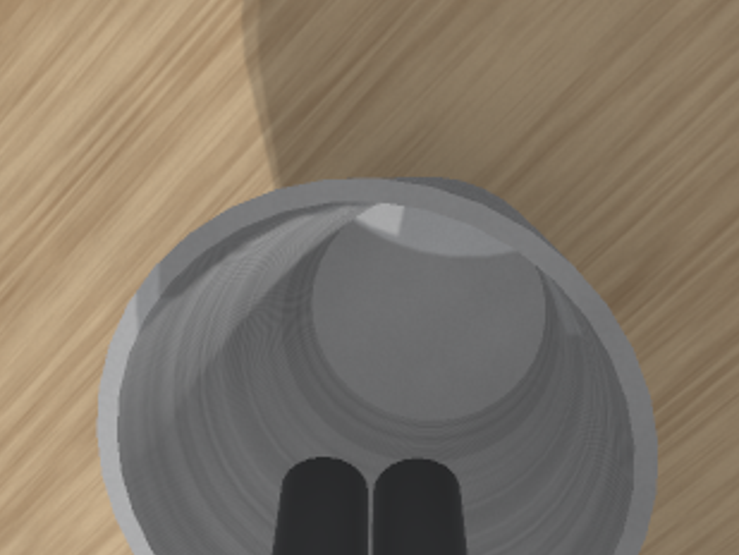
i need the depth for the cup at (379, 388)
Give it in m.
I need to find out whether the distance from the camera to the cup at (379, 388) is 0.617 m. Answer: about 0.217 m
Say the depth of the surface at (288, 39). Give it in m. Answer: about 0.207 m
